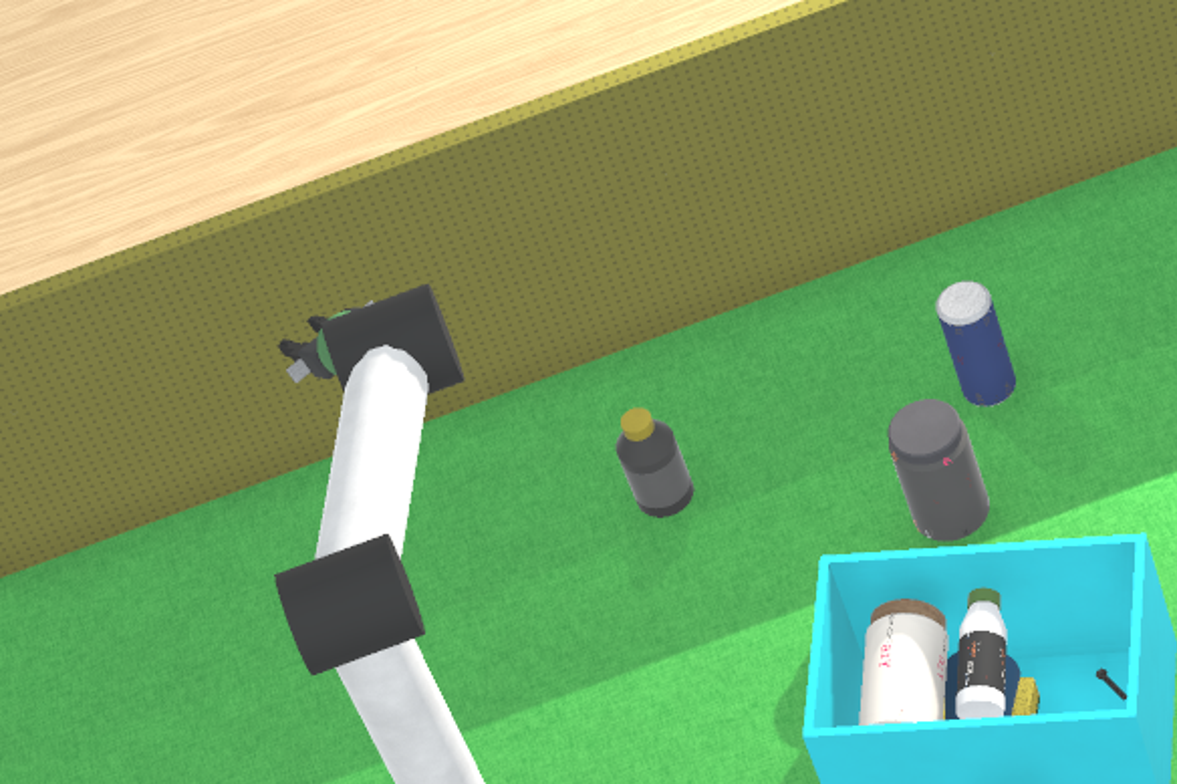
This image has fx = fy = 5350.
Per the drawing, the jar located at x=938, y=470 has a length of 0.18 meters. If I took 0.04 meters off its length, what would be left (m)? 0.14
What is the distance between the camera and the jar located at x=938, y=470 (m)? 6.27
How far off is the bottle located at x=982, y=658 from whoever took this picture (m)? 6.04
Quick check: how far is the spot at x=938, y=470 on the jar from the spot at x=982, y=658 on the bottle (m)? 0.32
